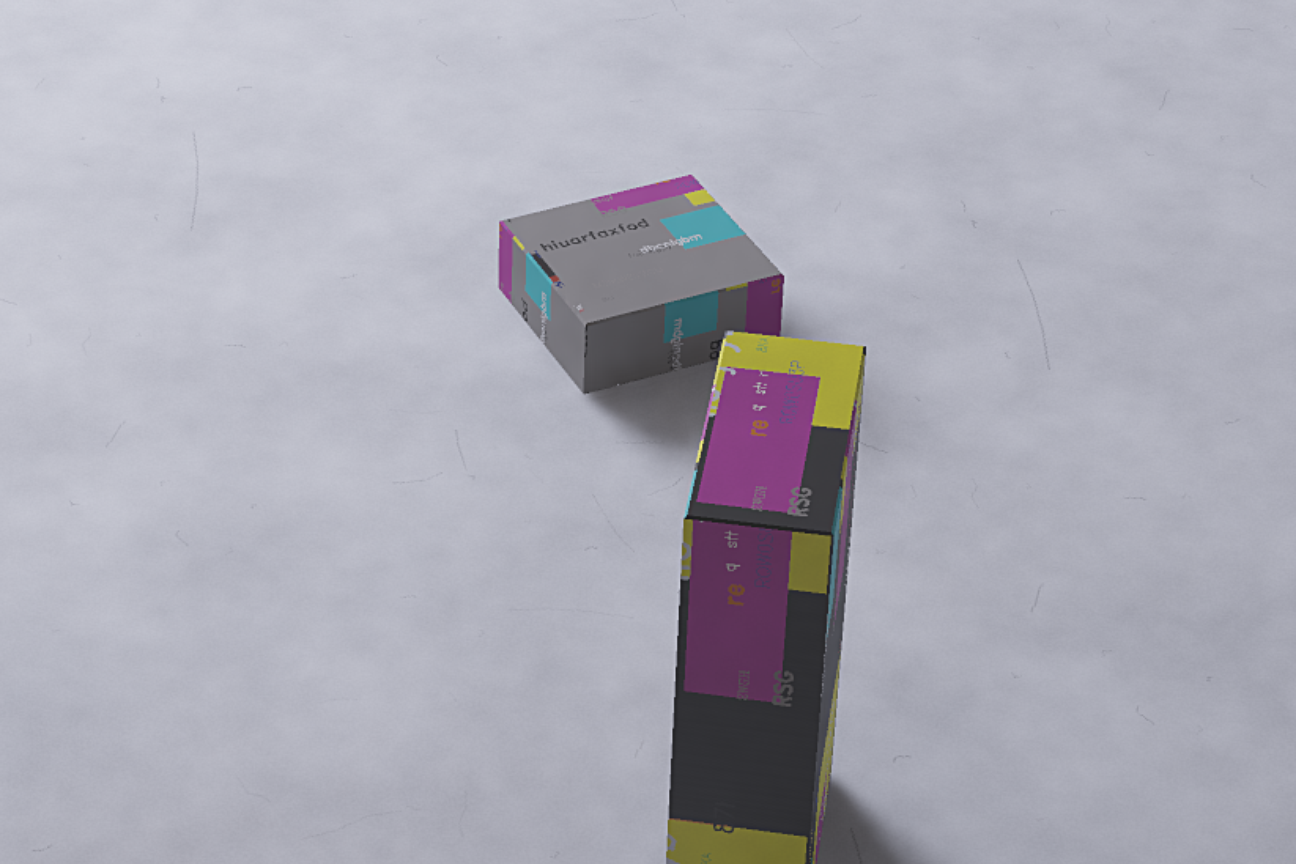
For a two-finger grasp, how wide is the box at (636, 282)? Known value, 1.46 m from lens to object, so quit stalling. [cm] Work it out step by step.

Distance ≈ 146.0 cm (given)
Edge pixels: (521, 312), (760, 252)
Apparent size = sqrt((760 - 521)^2 + (312 - 252)^2) = 246 px
Focal length ≈ 3920 px
True size = distance * apparent size / focal length = 146.0 * 246 / 3920 = 9.2 cm
